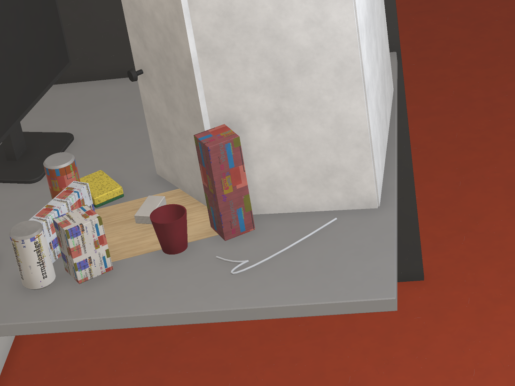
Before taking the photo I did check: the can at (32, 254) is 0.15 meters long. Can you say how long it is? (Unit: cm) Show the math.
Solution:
Physical span ≈ 15.0 cm, as given
So the length is 15.0 cm.
